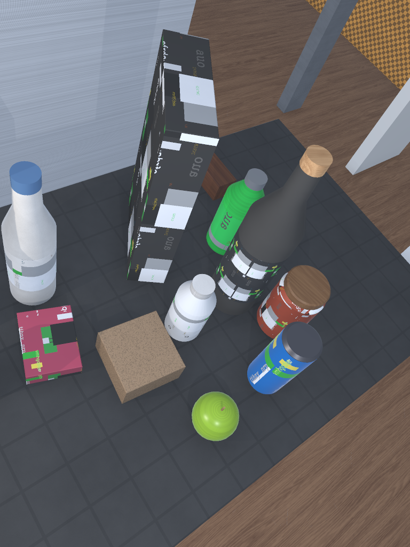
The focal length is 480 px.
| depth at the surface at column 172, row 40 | 0.543 m. |
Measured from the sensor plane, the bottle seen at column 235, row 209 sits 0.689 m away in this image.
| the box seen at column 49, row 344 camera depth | 0.601 m. |
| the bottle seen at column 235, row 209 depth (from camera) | 0.689 m. |
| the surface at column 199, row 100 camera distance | 0.503 m. |
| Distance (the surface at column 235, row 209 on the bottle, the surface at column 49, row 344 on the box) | 0.312 m. |
